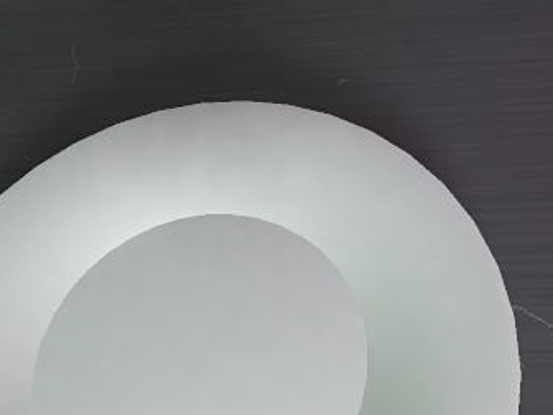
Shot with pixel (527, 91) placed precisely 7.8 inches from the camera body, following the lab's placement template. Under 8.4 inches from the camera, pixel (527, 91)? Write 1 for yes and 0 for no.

1

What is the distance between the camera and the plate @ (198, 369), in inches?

6.3 inches

